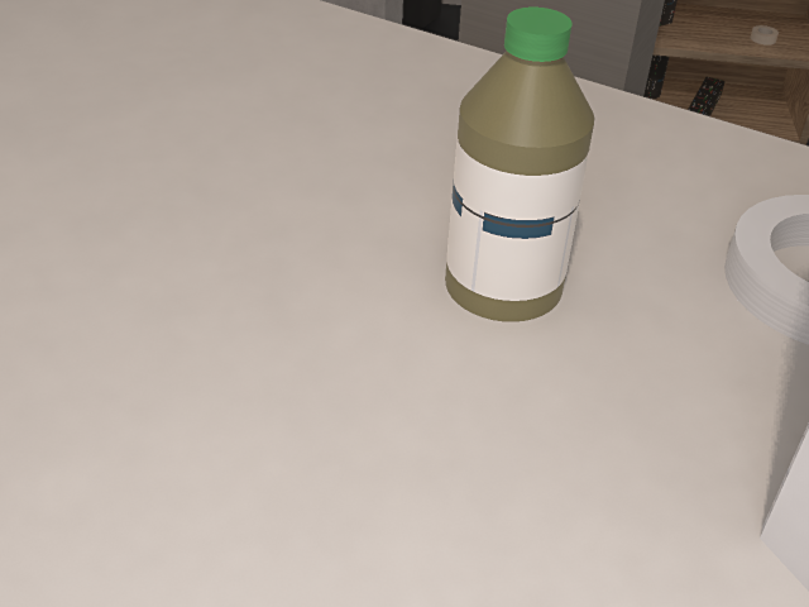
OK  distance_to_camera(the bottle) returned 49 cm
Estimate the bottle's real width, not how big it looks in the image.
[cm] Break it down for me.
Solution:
Depth ≈ 49.0 cm (from the question)
Edges: (455, 158), (584, 170)
Apparent size = sqrt((584 - 455)^2 + (170 - 158)^2) = 130 px
Focal length ≈ 990 px
Real size = depth * apparent size / focal length = 49.0 * 130 / 990 = 6.4 cm
